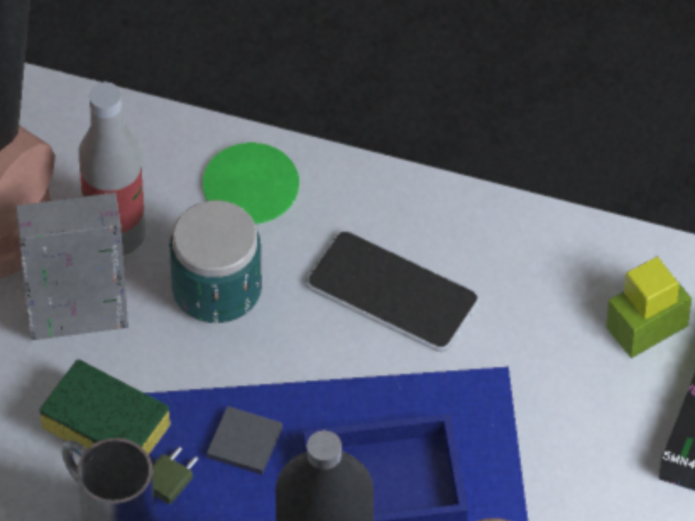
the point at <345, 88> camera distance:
5.1 m
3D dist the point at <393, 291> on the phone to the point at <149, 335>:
0.24 m
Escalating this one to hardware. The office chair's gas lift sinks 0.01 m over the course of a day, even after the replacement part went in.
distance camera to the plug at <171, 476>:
4.07 m
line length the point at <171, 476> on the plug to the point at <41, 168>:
0.33 m
